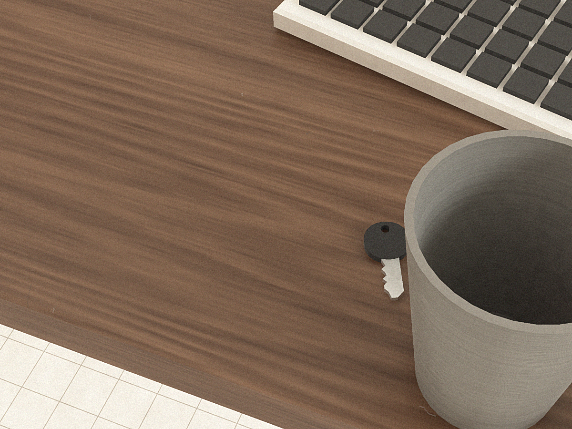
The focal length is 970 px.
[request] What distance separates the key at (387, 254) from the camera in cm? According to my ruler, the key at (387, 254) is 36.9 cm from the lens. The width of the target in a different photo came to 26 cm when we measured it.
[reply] 36.9 cm
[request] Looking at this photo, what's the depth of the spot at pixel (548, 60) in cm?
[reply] around 41.3 cm
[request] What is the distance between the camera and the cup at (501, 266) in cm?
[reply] around 33.4 cm
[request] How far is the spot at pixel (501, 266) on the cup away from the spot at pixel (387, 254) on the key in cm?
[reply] around 5 cm
